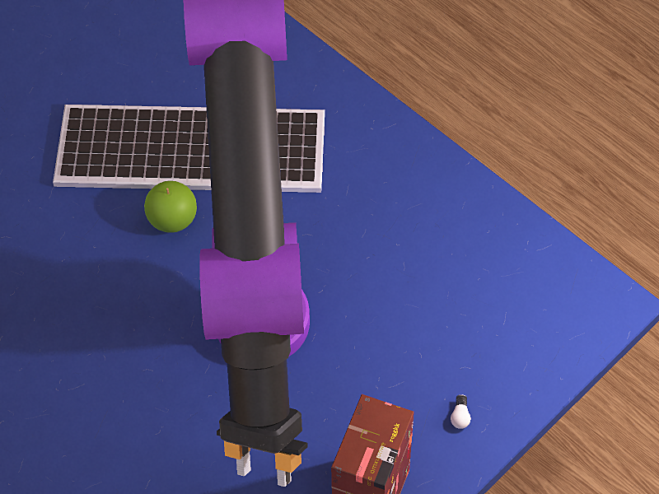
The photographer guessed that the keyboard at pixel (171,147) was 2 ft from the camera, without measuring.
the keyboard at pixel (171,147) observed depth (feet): 7
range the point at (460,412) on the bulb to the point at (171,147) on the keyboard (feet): 2
